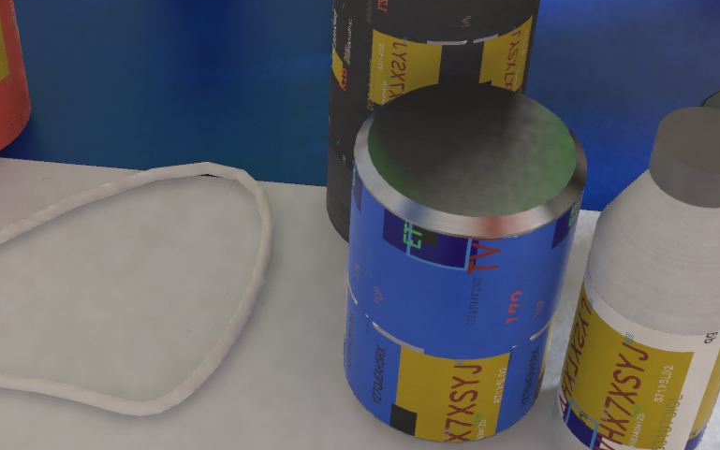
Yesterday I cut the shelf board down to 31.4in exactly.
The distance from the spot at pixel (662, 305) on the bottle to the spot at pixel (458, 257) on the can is 2.4in.
